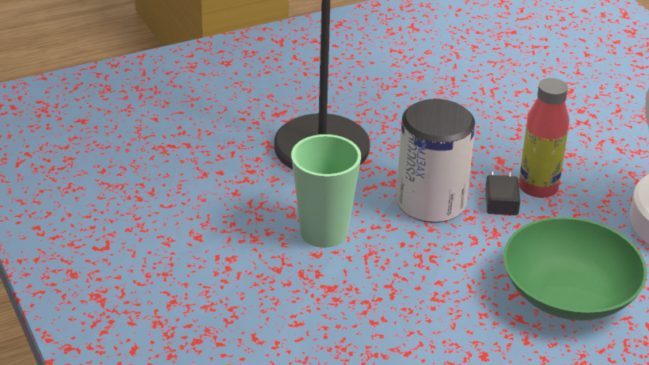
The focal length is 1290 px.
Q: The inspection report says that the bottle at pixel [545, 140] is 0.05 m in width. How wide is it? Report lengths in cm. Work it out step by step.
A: Real size ~ 5.0 cm (given)
Answer: 5.0 cm
